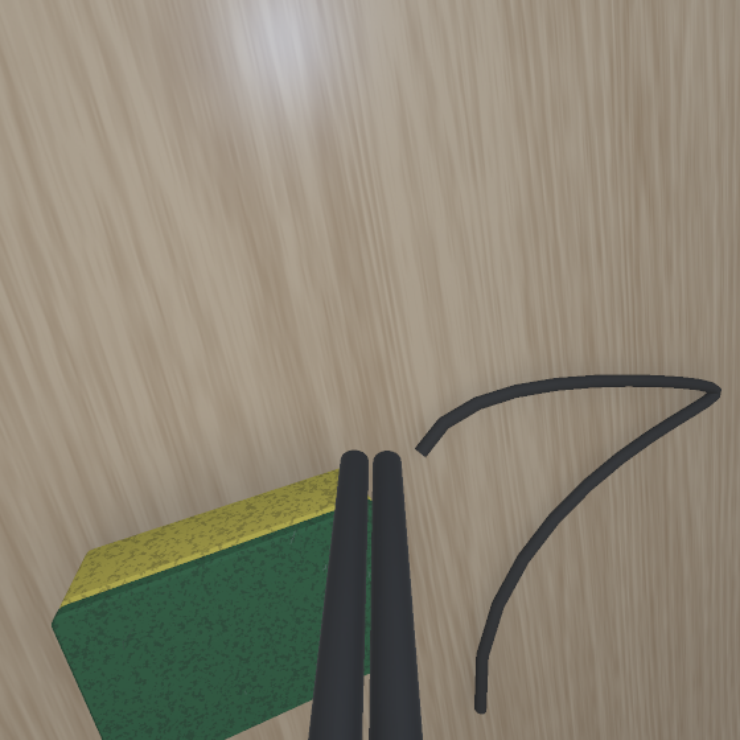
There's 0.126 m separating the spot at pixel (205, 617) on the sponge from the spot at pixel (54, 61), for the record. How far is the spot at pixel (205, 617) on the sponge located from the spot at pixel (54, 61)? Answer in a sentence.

The straight-line distance between the spot at pixel (205, 617) on the sponge and the spot at pixel (54, 61) is 0.126 m.

